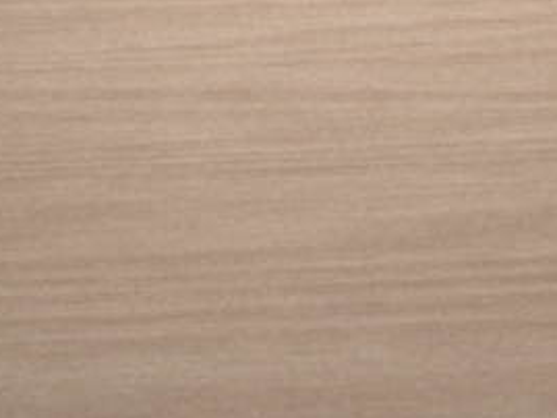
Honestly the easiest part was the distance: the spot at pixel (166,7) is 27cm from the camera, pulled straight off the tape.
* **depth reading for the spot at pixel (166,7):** 27cm
